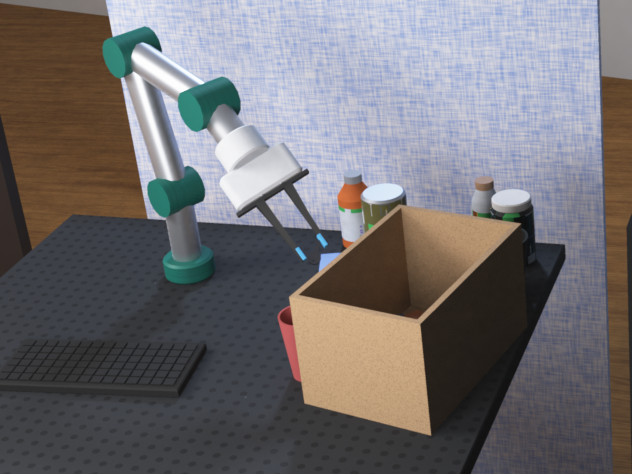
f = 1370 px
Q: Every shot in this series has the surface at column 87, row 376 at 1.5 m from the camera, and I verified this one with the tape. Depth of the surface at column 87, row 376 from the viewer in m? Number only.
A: 1.5
